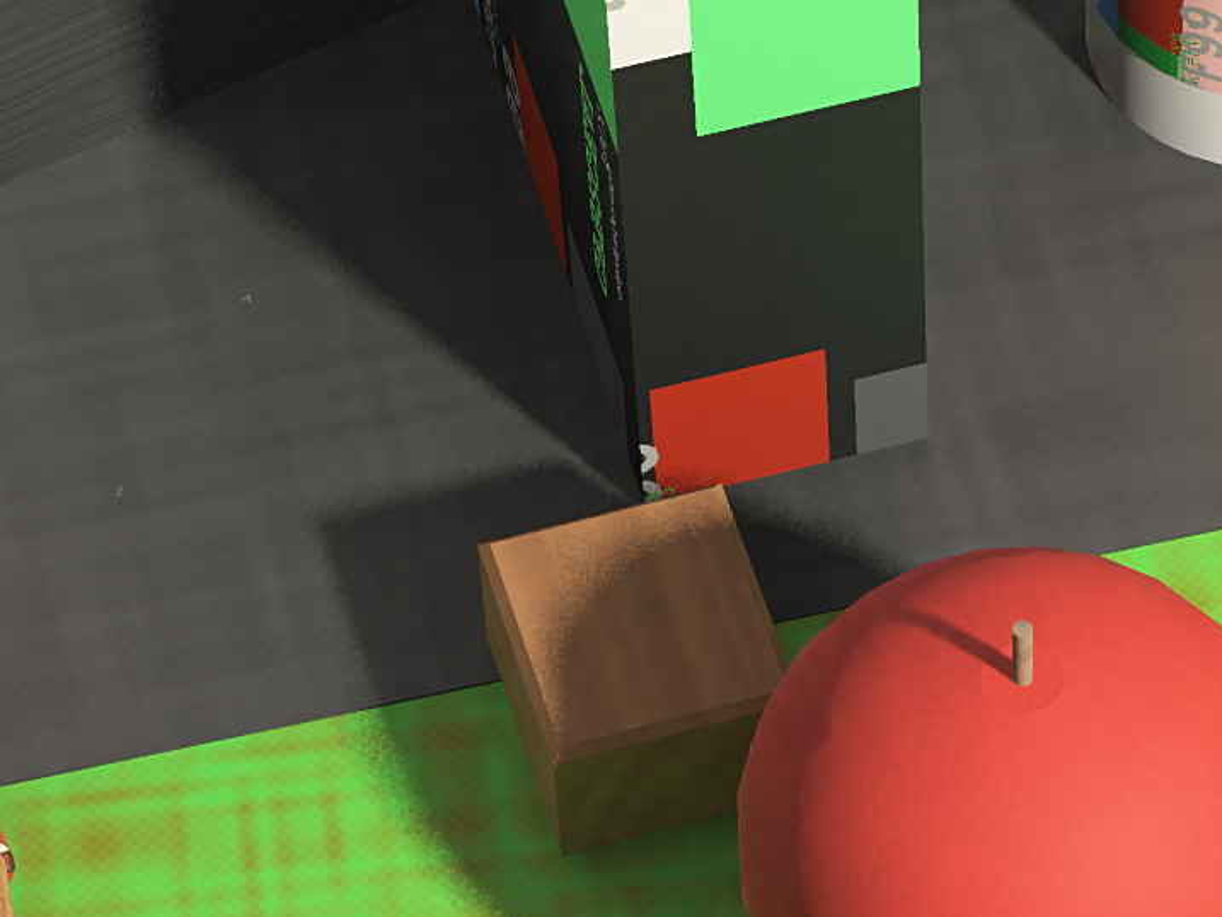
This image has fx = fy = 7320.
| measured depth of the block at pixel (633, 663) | 946 millimetres |
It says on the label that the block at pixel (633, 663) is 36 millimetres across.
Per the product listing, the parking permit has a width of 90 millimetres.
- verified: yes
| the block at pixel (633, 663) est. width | 36 millimetres |
